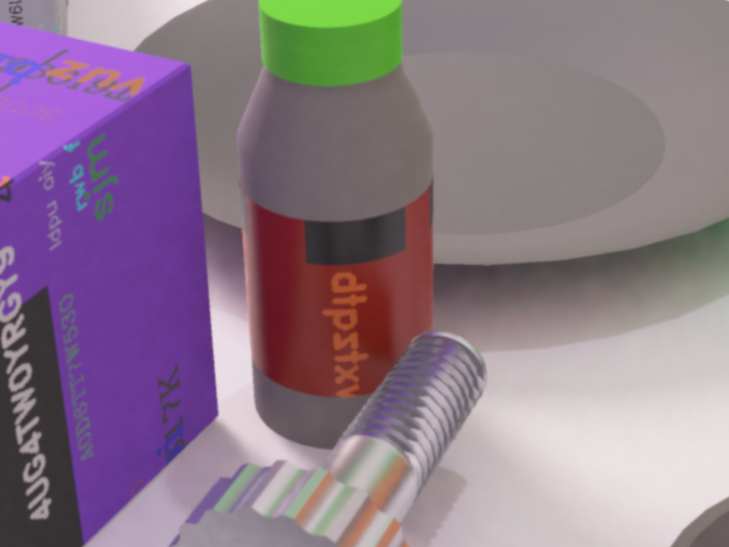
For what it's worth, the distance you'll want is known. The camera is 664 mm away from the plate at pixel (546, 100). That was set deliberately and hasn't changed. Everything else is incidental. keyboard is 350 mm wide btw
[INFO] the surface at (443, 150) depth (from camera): 630 mm
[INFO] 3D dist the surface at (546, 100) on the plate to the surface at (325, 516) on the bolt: 326 mm
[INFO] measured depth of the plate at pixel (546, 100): 664 mm
